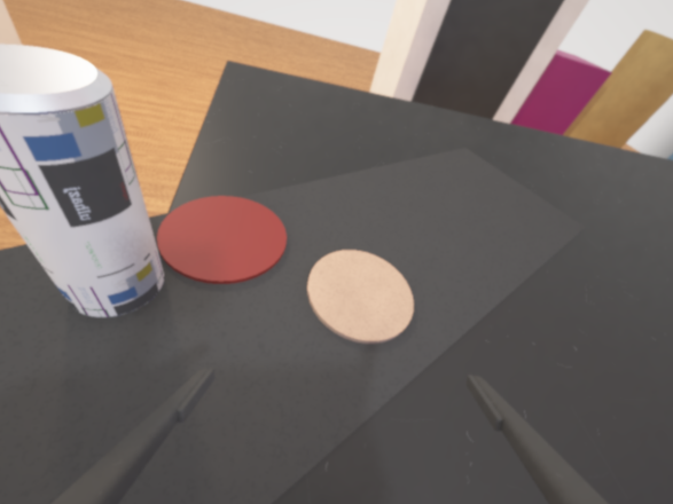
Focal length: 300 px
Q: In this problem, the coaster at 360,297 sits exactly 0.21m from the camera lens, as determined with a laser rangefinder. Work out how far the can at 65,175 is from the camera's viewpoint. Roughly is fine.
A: 0.1m
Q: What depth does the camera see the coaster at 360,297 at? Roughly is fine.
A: 0.21m
